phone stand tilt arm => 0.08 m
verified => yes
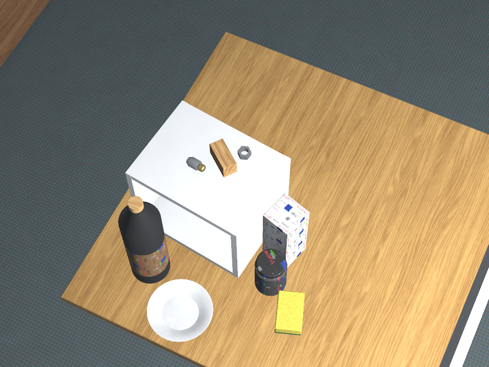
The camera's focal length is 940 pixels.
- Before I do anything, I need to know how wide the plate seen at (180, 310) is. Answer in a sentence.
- It measures about 0.14 m.
